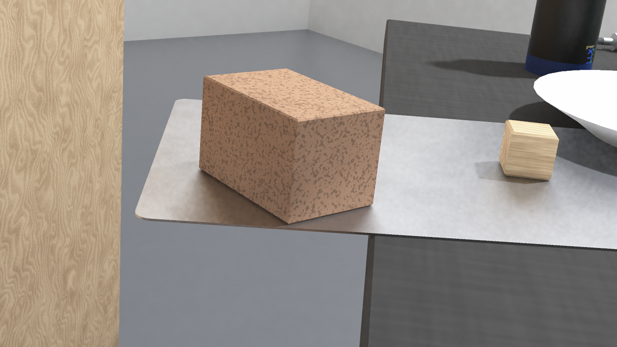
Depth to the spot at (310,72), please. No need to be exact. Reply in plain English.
Relative to the camera, the spot at (310,72) sits at a depth of 3.68 metres.
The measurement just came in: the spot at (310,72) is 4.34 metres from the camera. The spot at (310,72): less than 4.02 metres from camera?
nope
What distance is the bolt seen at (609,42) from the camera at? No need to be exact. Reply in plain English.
The distance between the lens and the bolt seen at (609,42) is 1.05 metres.
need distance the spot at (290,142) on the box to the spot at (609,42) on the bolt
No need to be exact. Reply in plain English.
As the crow flies, the spot at (290,142) on the box to the spot at (609,42) on the bolt is 0.72 metres.
